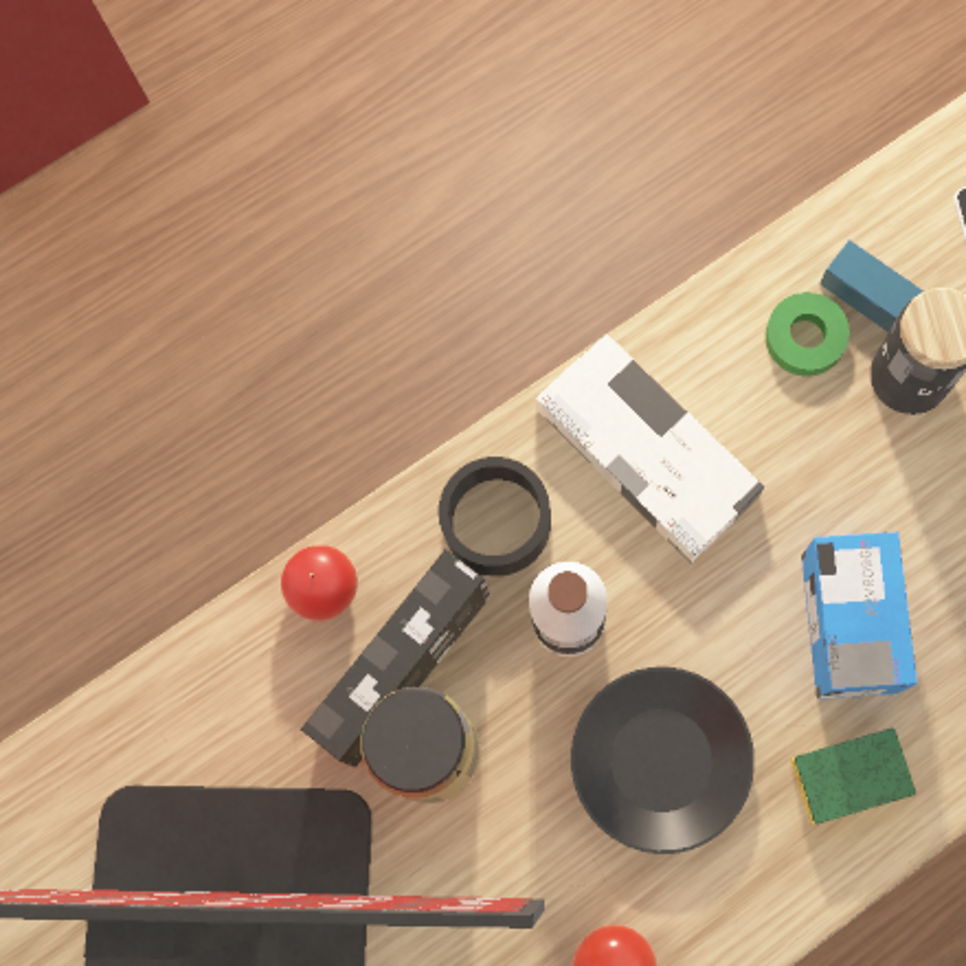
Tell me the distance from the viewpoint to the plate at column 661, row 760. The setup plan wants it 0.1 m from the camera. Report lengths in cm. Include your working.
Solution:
Real size ≈ 14.8 cm
Edges: (571, 760), (754, 760)
Size in pixels = 754 − 571 = 183 px
Focal length ≈ 1510 px
Distance = focal length × real size / size in pixels = 1510 × 14.8 / 183 = 122.1 cm
